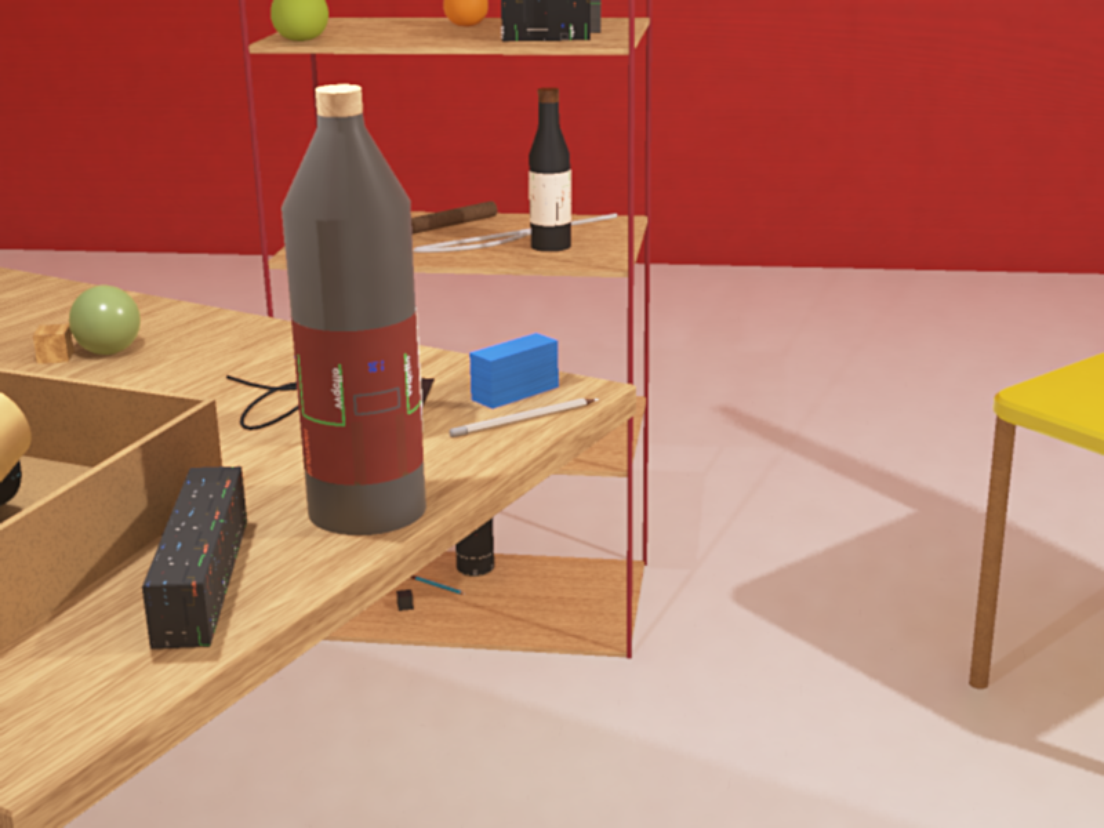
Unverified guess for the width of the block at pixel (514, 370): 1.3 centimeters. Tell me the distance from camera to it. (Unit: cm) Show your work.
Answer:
Actual size ≈ 5.1 cm
Edge pixels: (506, 343), (522, 398)
Size in the image = √((522 − 506)² + (398 − 343)²) = 57 px
Focal length ≈ 1500 px
Distance from the camera = focal length × actual size / size in the image = 1500 × 5.1 / 57 = 134.2 cm
